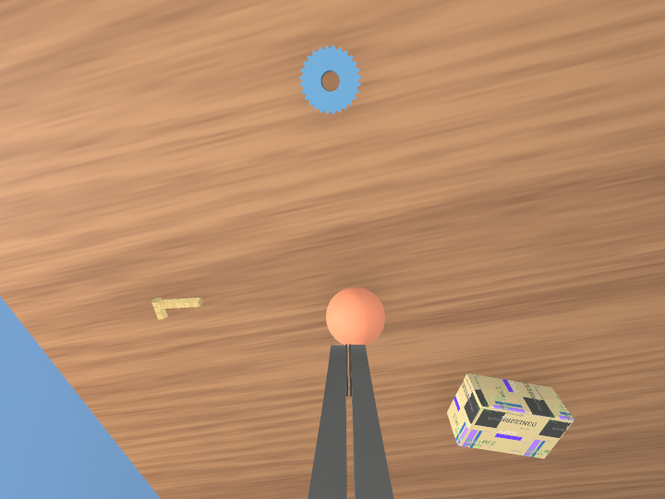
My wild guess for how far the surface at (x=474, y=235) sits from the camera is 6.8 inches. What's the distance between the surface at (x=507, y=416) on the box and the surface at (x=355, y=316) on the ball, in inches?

6.3 inches.

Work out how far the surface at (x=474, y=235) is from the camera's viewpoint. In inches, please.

9.2 inches.

